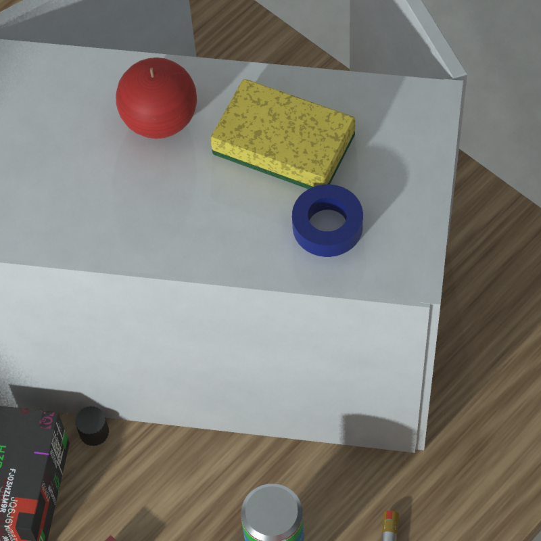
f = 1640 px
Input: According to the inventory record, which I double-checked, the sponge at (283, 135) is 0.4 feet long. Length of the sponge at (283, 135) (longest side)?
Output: 0.4 feet
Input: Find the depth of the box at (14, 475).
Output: approx. 5.5 feet
